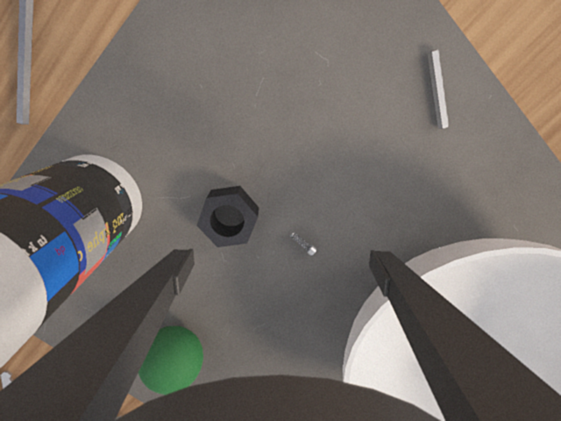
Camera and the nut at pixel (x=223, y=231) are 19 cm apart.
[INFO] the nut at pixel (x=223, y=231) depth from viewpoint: 19 cm
